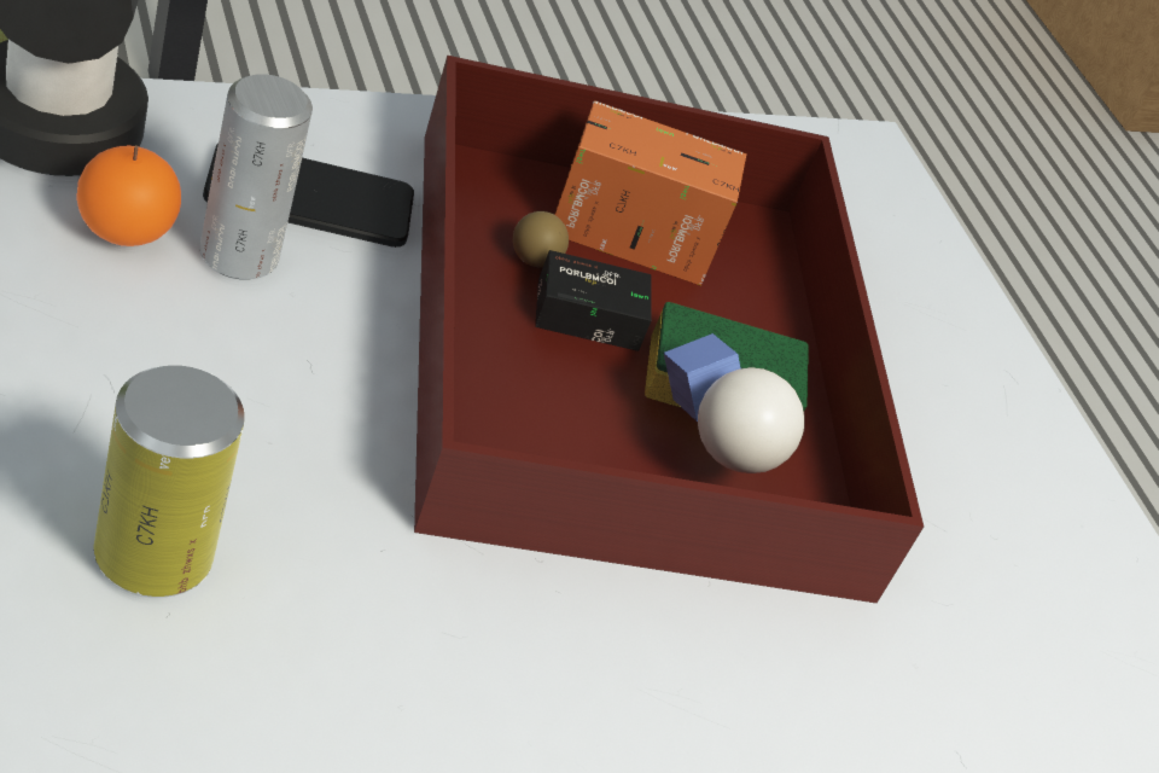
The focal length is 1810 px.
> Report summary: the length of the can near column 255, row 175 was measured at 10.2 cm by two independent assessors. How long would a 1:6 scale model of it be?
1.7 cm
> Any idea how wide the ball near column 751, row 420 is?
4.8 cm
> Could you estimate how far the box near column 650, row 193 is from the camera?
94.6 cm
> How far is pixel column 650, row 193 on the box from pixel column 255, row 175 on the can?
21.7 cm
